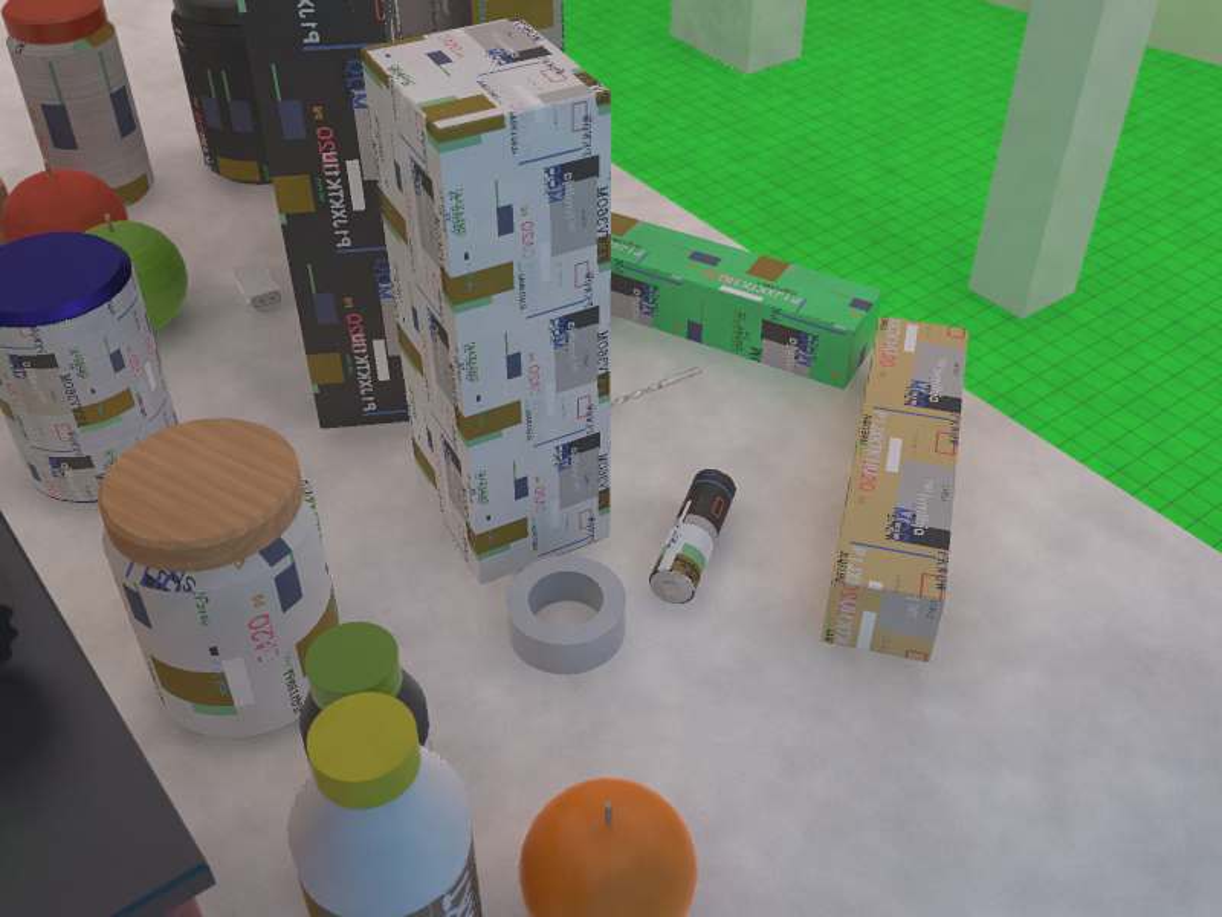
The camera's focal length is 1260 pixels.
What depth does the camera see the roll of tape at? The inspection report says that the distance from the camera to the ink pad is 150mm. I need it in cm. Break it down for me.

Actual size ≈ 4.9 cm
Opposite edges: (507, 614), (625, 614)
Apparent size = 625 - 507 = 118 px
Depth = focal length * actual size / apparent size = 1260 * 4.9 / 118 = 52.3 cm
